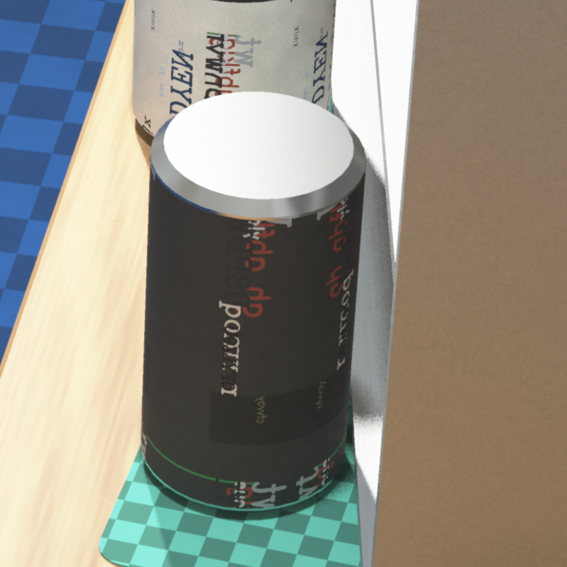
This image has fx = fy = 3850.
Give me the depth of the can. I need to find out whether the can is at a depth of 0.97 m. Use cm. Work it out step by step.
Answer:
Real size ≈ 13.3 cm
Edge pixels: (246, 511), (260, 91)
Size in the image = √((260 - 246)² + (511 - 91)²) = 420 px
Distance from the camera = focal length × real size / size in the image = 3850 × 13.3 / 420 = 121.9 cm
